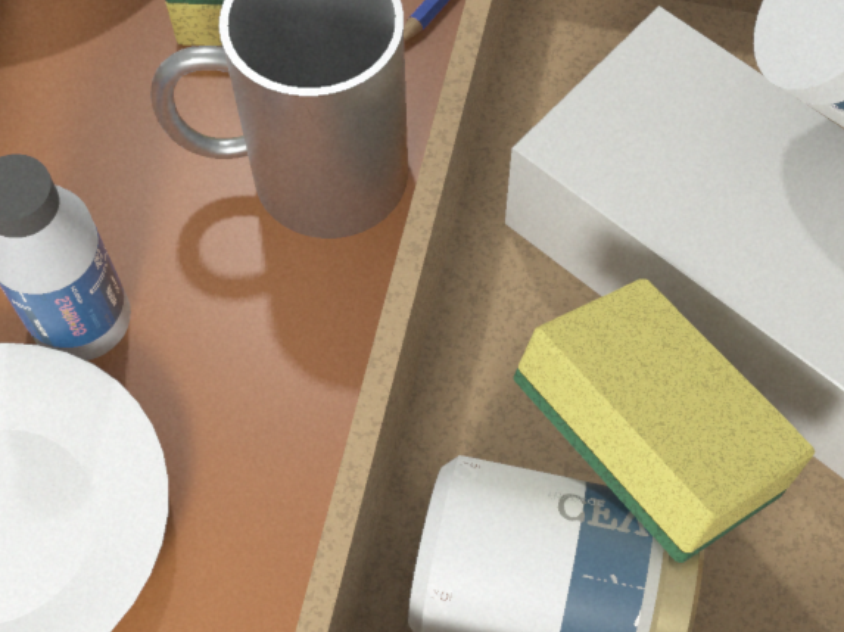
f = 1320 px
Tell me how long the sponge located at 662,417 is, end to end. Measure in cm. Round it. The overall length of the sponge located at 662,417 works out to 10cm.
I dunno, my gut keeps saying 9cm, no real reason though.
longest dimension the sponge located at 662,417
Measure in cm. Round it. The span of the sponge located at 662,417 along its longest direction is 10cm.
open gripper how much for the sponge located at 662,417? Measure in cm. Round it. Measured across, the sponge located at 662,417 comes to 7cm.
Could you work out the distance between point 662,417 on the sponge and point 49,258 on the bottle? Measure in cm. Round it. Straight-line distance, point 662,417 on the sponge to point 49,258 on the bottle: 25cm.
